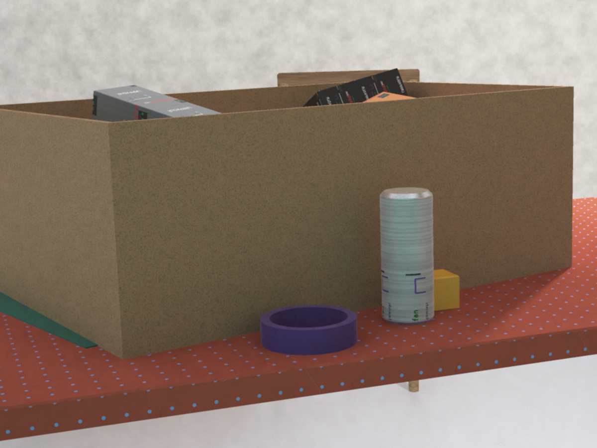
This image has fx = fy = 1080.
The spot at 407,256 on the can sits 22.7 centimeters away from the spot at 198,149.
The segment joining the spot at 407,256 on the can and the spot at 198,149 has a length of 22.7 centimeters.
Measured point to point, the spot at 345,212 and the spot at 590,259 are 39.5 centimeters apart.
